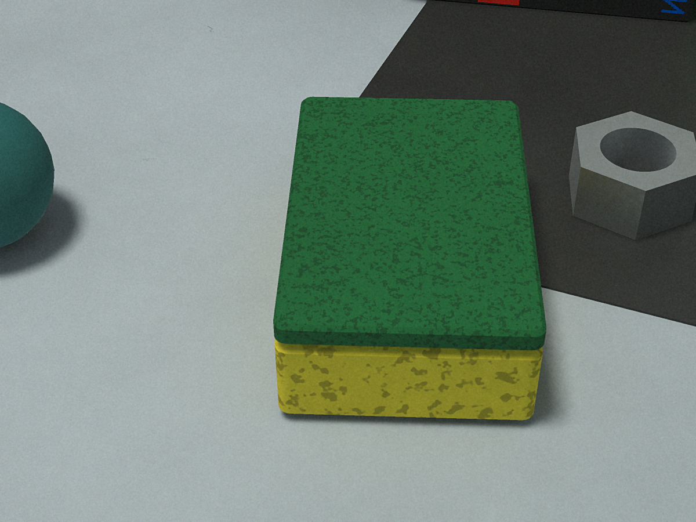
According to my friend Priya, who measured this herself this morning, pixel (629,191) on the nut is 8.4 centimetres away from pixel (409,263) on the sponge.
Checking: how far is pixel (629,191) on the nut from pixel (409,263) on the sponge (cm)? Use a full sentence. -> The direct distance between pixel (629,191) on the nut and pixel (409,263) on the sponge works out to 8.4 centimetres.
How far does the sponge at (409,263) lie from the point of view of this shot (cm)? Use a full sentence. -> The distance from the camera to the sponge at (409,263) is 28.5 centimetres.
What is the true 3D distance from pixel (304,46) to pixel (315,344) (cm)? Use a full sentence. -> Taking depth into account, pixel (304,46) and pixel (315,344) are 18.4 centimetres apart.
